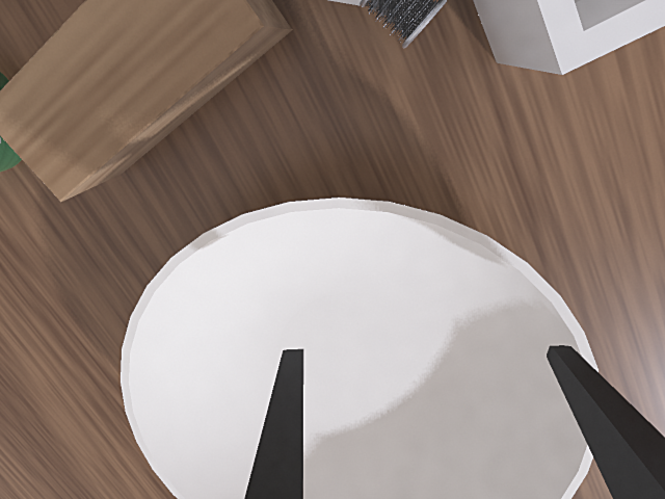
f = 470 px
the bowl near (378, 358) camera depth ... 192 millimetres.
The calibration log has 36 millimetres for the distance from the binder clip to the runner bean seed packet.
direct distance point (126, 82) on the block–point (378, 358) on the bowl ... 132 millimetres.
